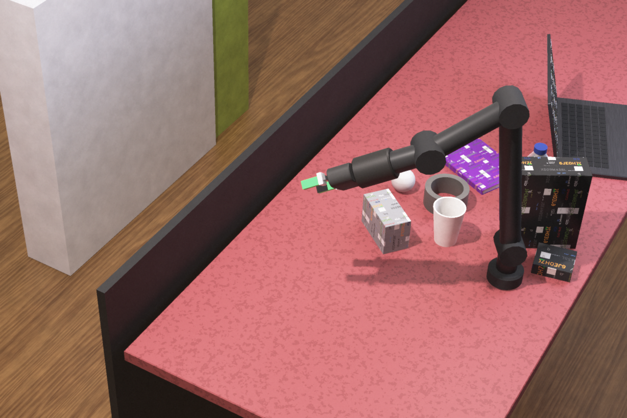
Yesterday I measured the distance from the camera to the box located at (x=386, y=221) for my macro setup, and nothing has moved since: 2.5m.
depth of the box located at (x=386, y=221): 2.5m
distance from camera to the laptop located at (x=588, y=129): 2.9m
